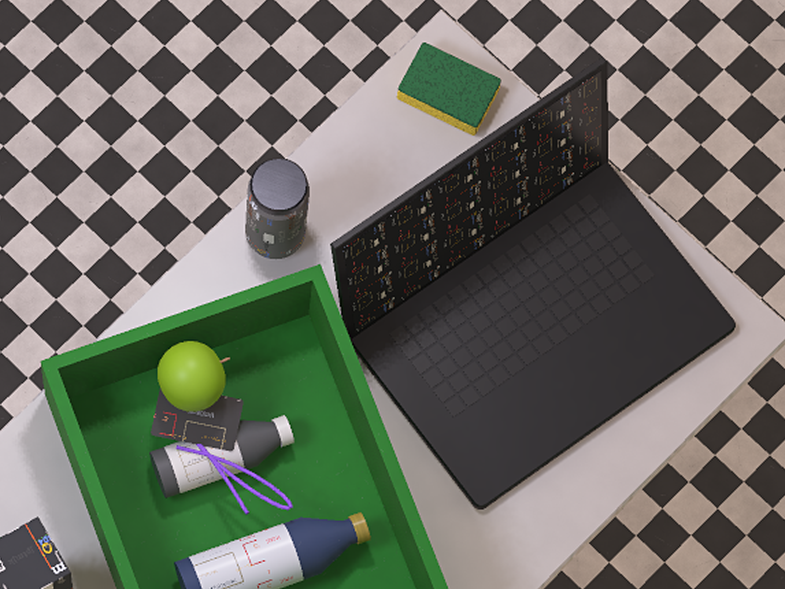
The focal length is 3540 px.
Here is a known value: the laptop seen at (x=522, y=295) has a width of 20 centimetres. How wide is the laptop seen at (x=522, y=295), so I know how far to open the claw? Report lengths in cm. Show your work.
Physical span ≈ 20.0 cm (given)
No estimate is needed, so the answer is 20.0 cm.
